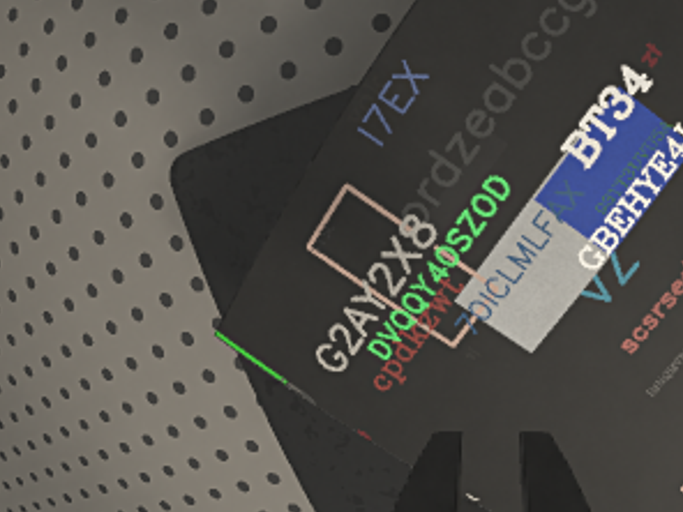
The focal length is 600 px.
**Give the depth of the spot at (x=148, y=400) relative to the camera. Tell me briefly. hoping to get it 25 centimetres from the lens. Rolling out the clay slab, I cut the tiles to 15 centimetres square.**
The camera sees the spot at (x=148, y=400) at a depth of 21.1 centimetres.

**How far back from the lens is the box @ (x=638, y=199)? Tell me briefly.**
The box @ (x=638, y=199) has a depth from the camera of 12 centimetres.

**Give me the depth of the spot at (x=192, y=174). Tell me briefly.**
The camera sees the spot at (x=192, y=174) at a depth of 17.8 centimetres.

